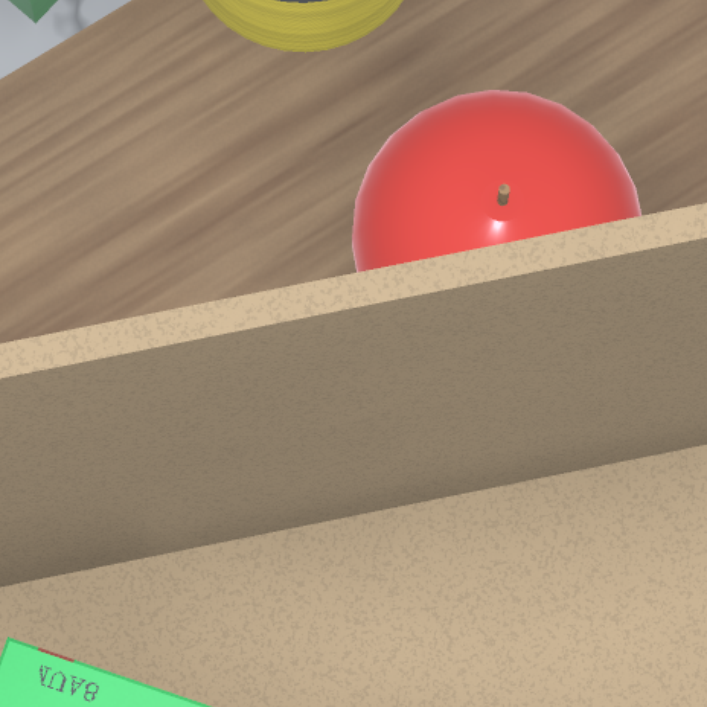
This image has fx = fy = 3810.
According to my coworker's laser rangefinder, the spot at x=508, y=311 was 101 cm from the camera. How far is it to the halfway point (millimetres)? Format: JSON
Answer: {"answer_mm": 505}
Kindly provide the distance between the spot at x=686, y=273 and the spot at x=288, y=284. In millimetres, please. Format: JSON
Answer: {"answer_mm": 293}
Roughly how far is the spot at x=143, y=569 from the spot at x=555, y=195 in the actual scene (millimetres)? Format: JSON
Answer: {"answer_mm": 188}
